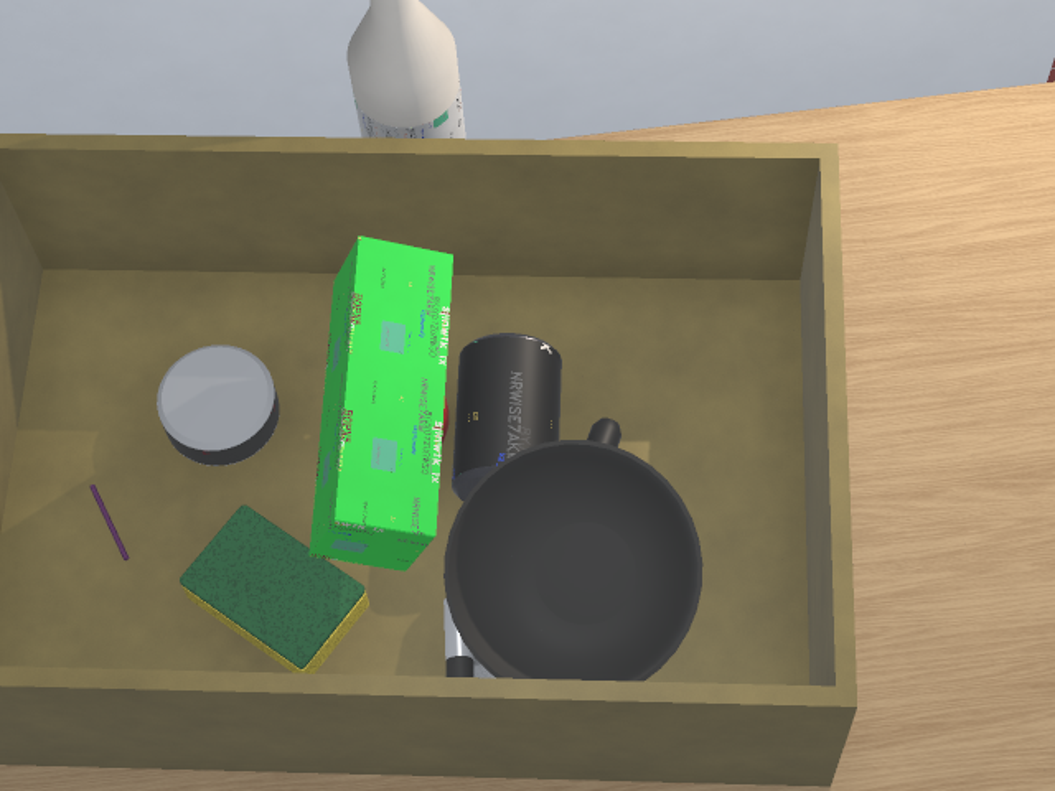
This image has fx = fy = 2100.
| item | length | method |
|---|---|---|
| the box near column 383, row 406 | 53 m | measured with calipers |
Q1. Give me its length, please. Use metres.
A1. I think there's been a mix-up: it looks like 0.22 m, not 53 m.

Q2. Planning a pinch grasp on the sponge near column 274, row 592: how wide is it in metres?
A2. 0.08 m

